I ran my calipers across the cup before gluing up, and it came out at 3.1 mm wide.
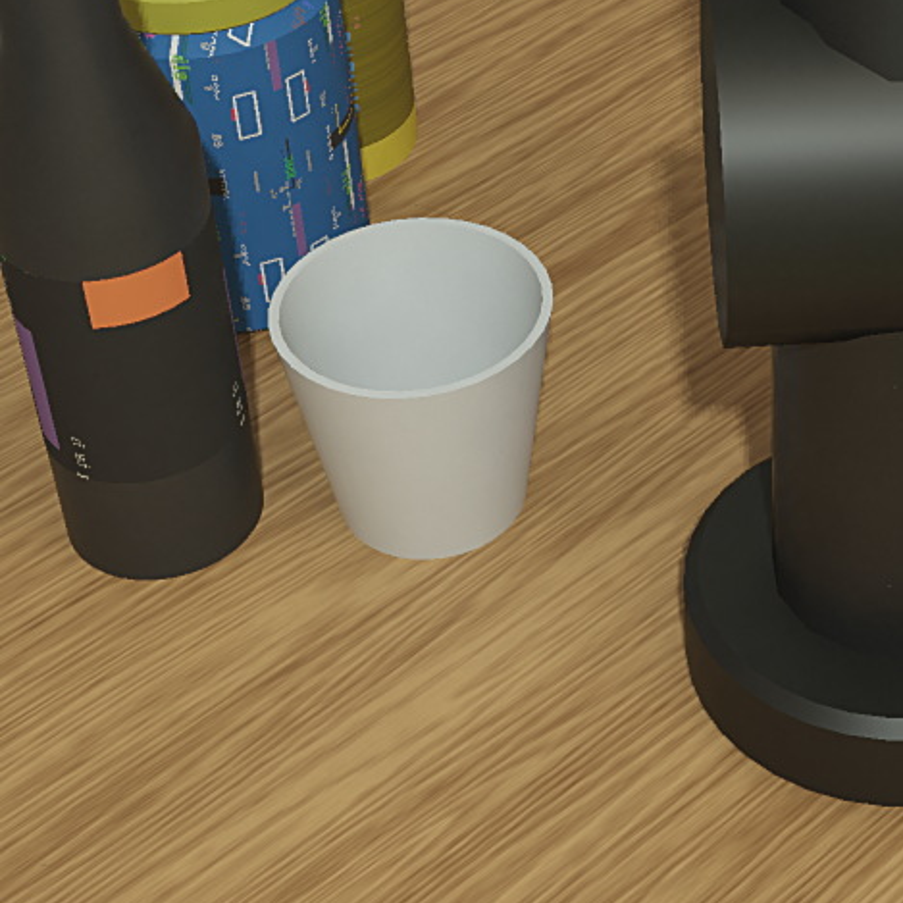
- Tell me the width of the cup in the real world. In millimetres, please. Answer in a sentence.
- I think there's been a mix-up: it looks like 76 mm, not 3.1 mm.
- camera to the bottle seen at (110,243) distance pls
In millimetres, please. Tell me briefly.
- Roughly 643 mm from the viewpoint.
